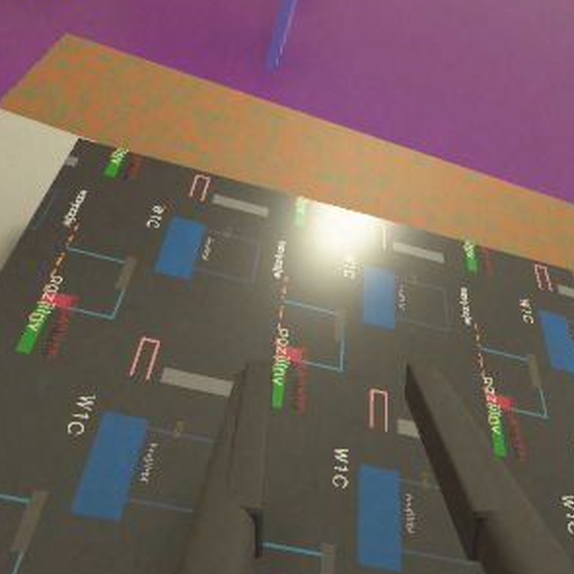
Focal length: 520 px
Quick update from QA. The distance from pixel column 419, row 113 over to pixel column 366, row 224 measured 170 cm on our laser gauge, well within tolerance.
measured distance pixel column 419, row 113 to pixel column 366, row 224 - 170 cm.
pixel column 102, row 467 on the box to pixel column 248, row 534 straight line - 8.1 cm.
